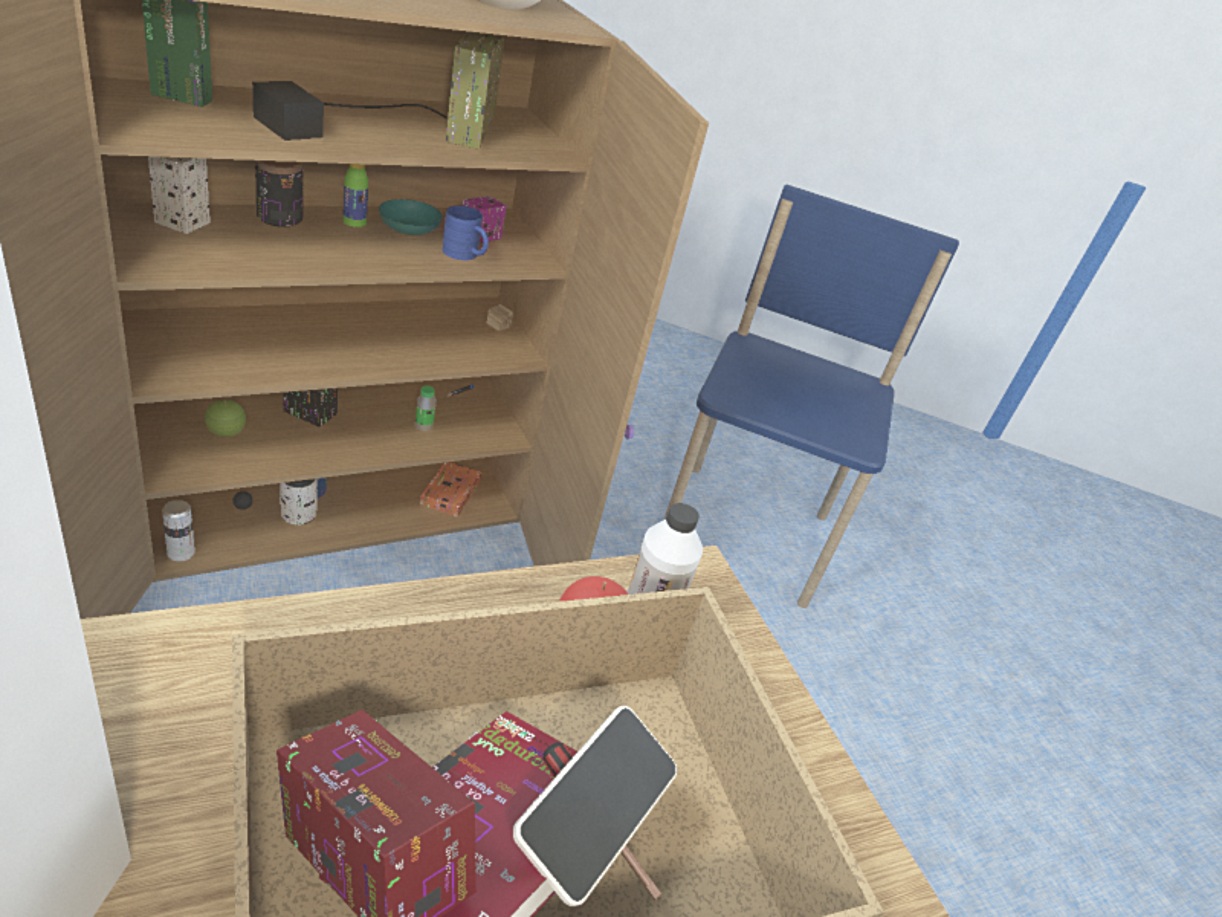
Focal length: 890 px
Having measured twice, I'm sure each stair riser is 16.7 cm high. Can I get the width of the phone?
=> 6.8 cm.
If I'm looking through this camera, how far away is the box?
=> 52.8 cm.
